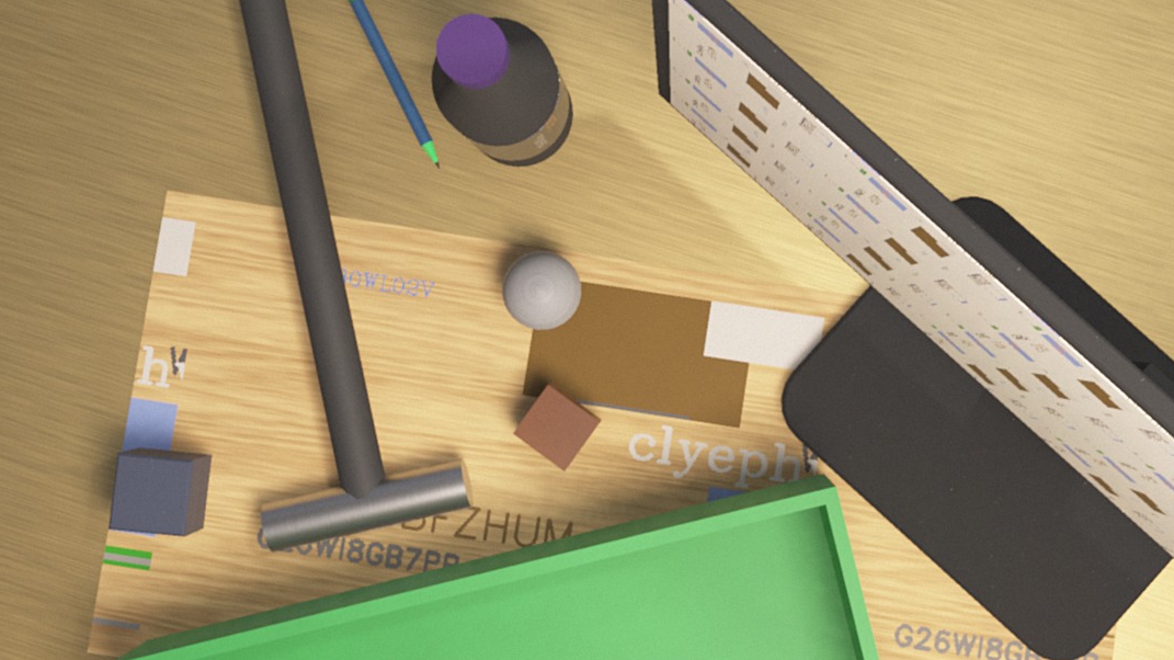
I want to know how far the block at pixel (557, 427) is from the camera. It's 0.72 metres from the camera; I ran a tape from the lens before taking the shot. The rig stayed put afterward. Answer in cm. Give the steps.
Distance ≈ 72.0 cm (as stated)
So the depth is 72.0 cm.
